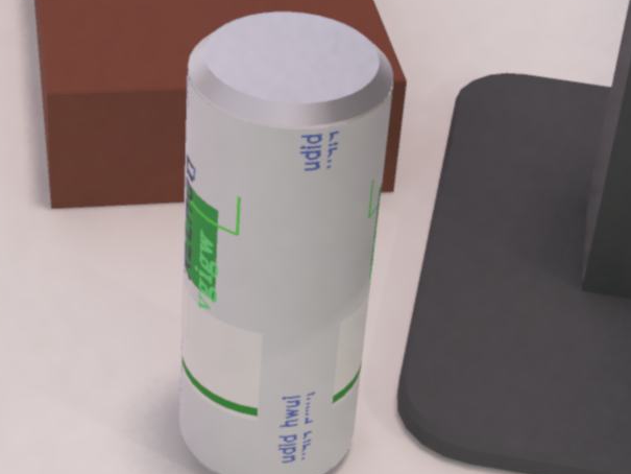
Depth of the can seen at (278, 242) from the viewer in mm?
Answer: Depth: 421 millimeters.
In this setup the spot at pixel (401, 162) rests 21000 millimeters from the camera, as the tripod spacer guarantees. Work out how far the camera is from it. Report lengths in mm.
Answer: About 620 millimeters, going by the photo. Is 21000 millimeters a typo?
